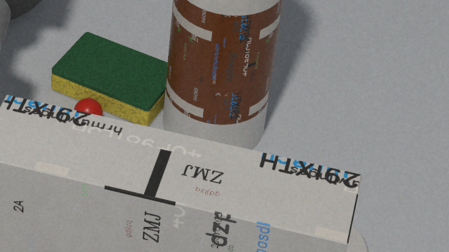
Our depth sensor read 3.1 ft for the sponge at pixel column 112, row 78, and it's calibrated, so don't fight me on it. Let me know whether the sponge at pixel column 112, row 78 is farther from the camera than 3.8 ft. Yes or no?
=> No
